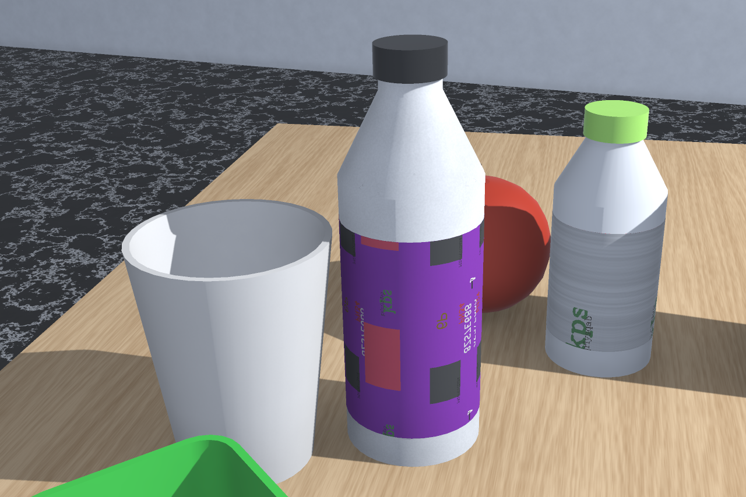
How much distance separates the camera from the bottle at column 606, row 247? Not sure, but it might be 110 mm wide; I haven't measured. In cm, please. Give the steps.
Real span ≈ 5.4 cm
Opposite edges: (550, 234), (663, 242)
Span in the image = sqrt((663 - 550)^2 + (242 - 234)^2) = 113 px
Focal length ≈ 960 px
Depth = focal length * real span / span in the image = 960 * 5.4 / 113 = 45.9 cm
